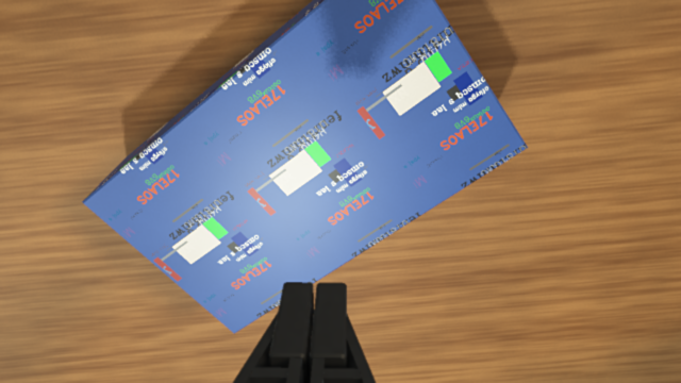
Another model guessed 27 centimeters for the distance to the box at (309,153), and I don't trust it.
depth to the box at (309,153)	20 centimeters
